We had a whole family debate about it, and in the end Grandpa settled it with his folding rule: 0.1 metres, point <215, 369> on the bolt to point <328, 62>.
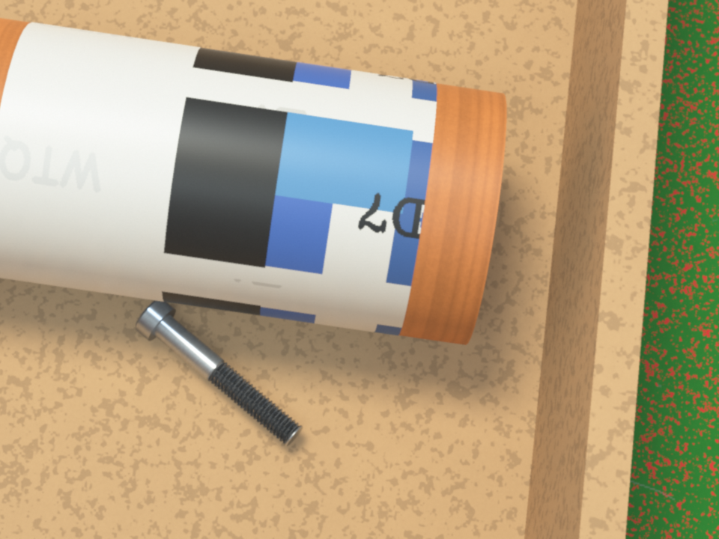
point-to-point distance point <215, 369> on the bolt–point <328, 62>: 0.1 metres.
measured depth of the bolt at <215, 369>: 0.492 metres.
